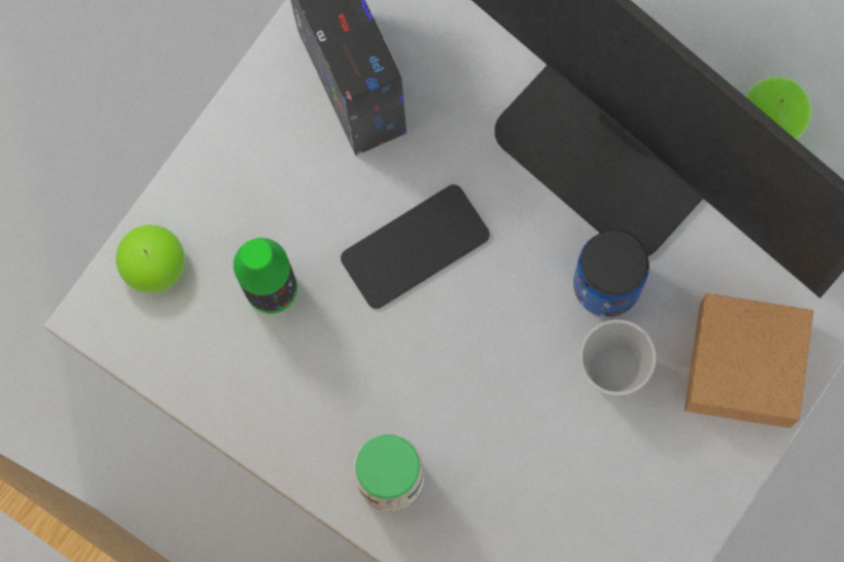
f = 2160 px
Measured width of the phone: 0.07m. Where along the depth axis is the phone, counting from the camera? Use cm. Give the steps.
Physical span = 7.0 cm (from the question)
Edges: (397, 218), (432, 274)
Span in the image = sqrt((432 - 397)^2 + (274 - 218)^2) = 66 px
Distance = focal length * physical span / span in the image = 2160 * 7.0 / 66 = 229.1 cm
